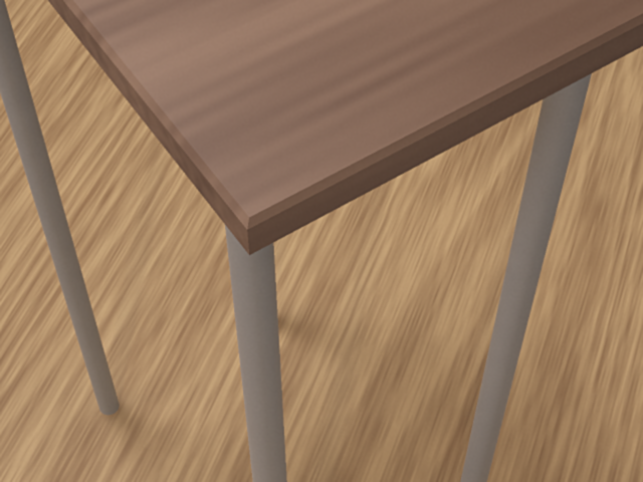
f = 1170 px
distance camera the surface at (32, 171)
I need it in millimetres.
334 mm
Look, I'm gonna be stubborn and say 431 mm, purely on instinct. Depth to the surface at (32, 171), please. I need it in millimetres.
334 mm
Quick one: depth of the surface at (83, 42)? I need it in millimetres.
191 mm
